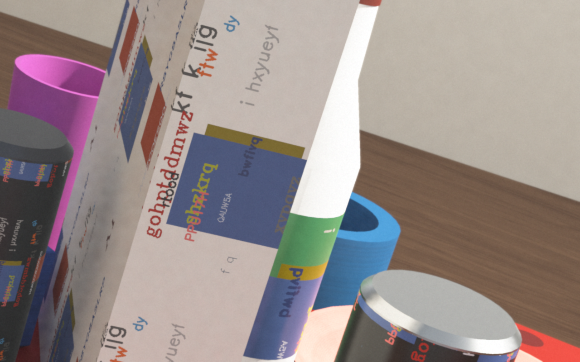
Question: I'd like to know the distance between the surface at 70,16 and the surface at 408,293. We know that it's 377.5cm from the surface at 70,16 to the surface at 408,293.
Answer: 377.5cm

